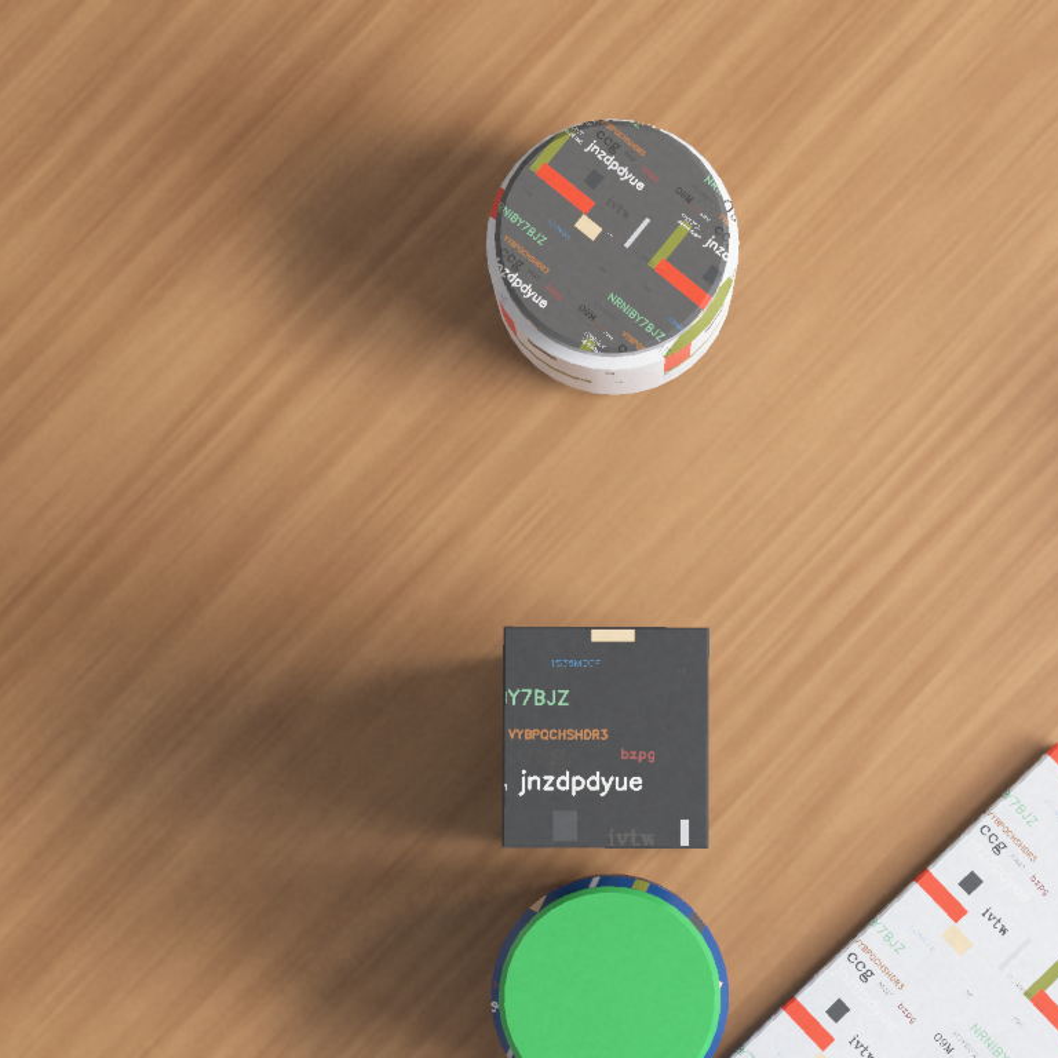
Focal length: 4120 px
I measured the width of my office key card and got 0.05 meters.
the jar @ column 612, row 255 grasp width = 0.09 meters
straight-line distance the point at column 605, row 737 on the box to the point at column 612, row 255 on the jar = 0.19 meters
